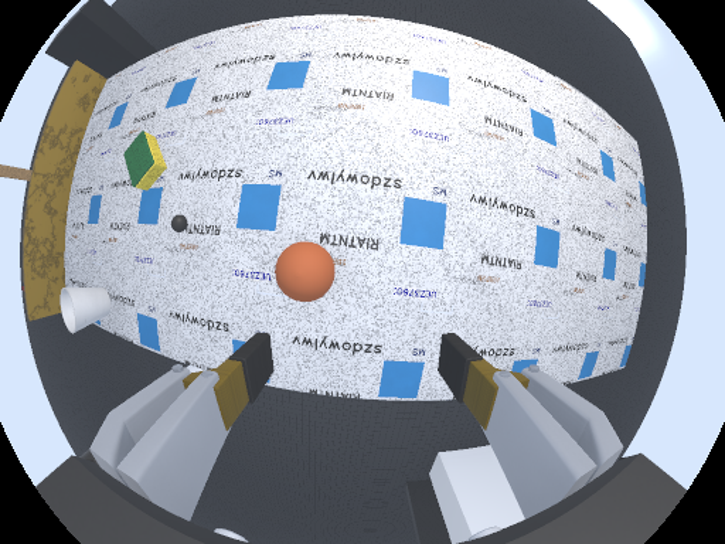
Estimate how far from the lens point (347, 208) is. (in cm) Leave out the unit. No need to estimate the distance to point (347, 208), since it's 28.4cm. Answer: 28.4
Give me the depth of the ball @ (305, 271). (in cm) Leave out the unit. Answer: 22.5
